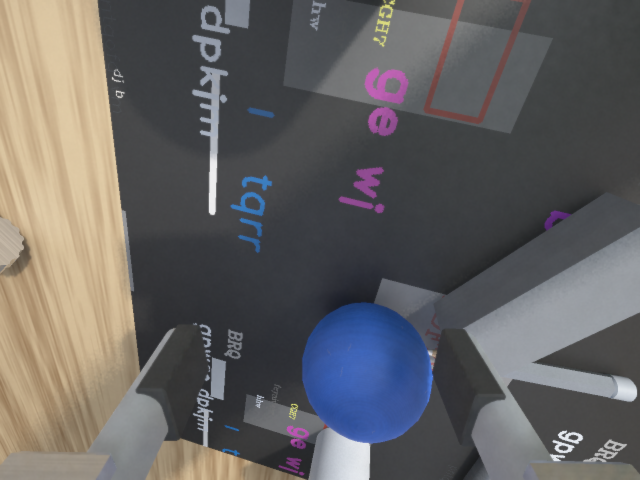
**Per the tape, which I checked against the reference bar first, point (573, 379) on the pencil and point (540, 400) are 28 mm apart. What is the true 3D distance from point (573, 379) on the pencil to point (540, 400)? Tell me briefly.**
28 mm, as you mentioned.

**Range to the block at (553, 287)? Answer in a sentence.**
That's 107 mm.

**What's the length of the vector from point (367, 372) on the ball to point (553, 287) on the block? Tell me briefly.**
Straight line: 73 mm.

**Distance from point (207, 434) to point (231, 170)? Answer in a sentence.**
It comes to 208 mm.

